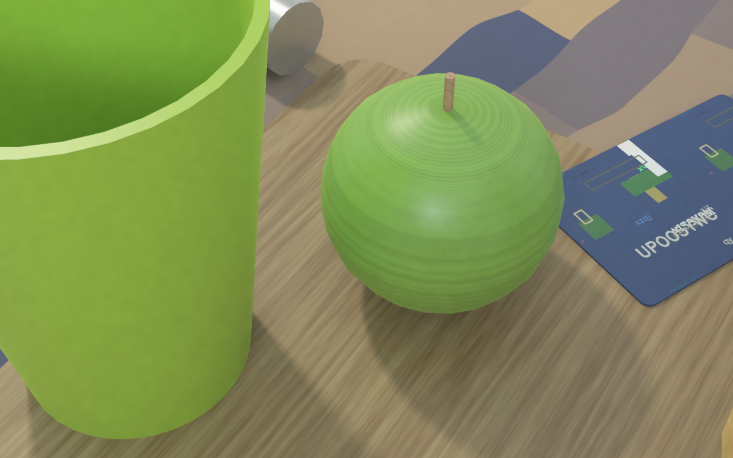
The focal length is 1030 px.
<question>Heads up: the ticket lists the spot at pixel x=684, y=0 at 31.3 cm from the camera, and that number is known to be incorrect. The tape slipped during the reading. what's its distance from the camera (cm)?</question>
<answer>38.3 cm</answer>
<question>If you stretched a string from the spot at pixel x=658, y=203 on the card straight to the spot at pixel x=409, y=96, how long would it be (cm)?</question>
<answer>9.7 cm</answer>
